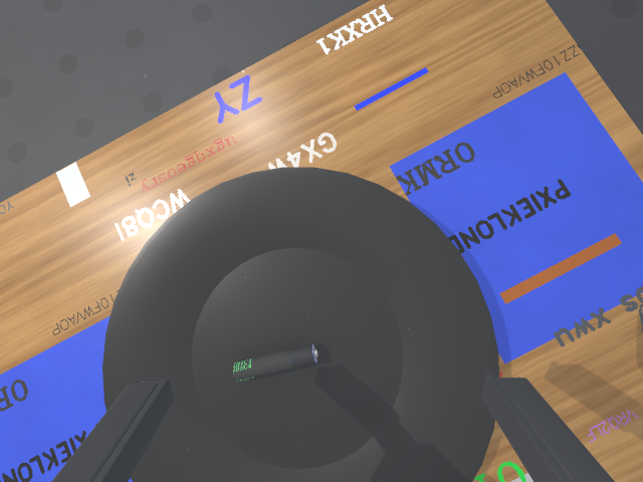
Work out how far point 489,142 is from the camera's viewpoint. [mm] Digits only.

162

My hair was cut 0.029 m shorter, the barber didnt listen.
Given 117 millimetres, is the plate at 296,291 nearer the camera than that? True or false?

False

